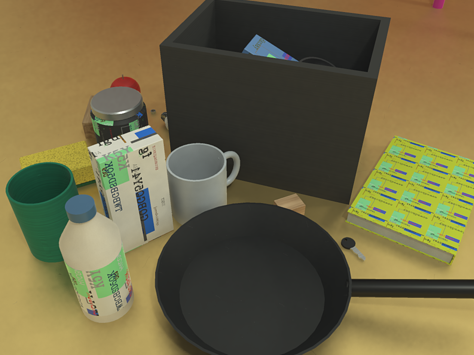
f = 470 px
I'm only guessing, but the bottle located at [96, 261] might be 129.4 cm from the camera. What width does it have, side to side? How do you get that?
Distance from the camera ≈ 52.2 cm
Opposite edges: (66, 267), (123, 248)
Apparent size = sqrt((123 - 66)^2 + (267 - 248)^2) = 60 px
Actual size = distance from the camera * apparent size / focal length = 52.2 * 60 / 470 = 6.7 cm
